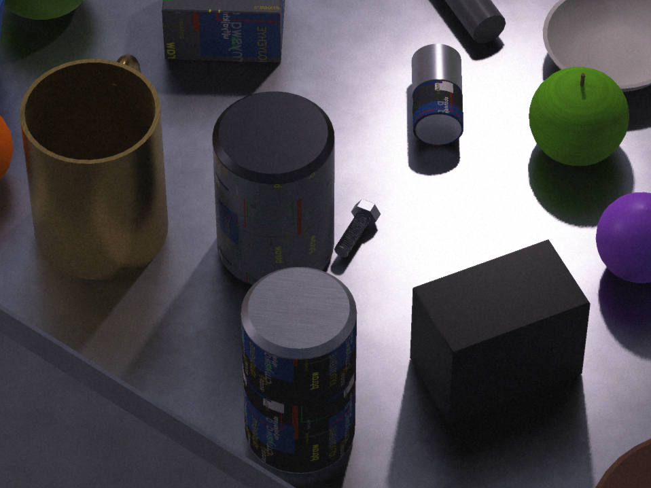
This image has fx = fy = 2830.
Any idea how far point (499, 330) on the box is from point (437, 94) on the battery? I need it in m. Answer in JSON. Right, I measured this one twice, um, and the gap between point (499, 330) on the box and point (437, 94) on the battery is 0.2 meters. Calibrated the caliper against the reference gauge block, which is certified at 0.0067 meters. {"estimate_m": 0.2}
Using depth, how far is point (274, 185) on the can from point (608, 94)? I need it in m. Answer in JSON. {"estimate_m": 0.22}
